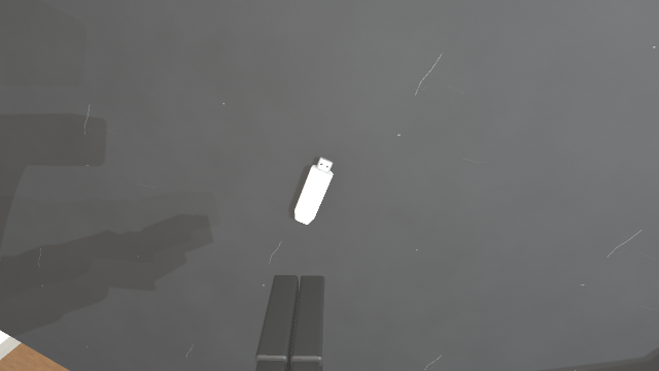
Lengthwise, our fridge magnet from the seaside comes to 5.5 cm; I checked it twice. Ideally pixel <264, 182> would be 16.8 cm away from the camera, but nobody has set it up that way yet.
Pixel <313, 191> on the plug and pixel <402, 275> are 8.8 cm apart.
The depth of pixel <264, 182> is 20.2 cm.
